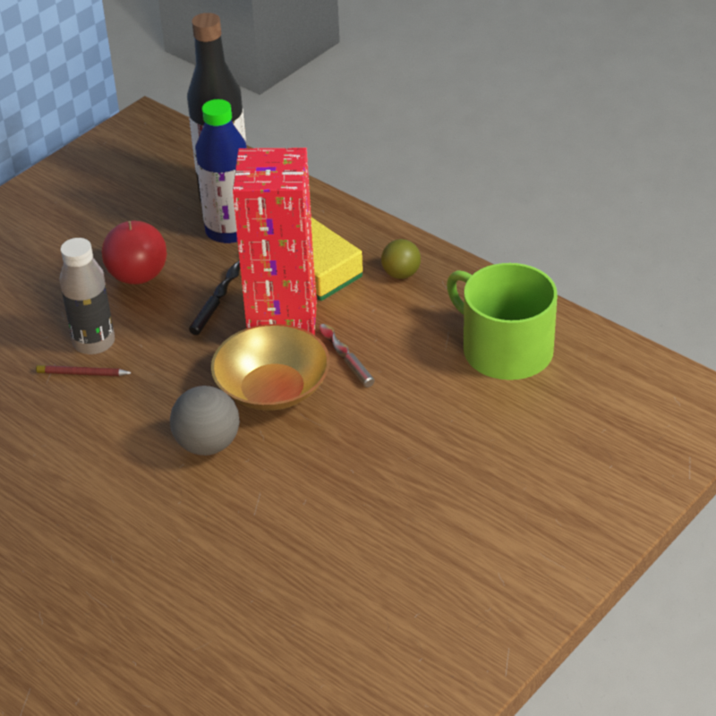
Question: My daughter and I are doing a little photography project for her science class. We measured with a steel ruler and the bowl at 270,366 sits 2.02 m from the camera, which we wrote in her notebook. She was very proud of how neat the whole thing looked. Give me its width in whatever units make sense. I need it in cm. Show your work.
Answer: Distance from the camera ~ 202.0 cm (from the question)
Endpoints: (211, 367), (328, 367)
Span in the image = 328 - 211 = 117 px
Focal length ~ 1640 px
Real span = distance from the camera * span in the image / focal length = 202.0 * 117 / 1640 = 14.4 cm
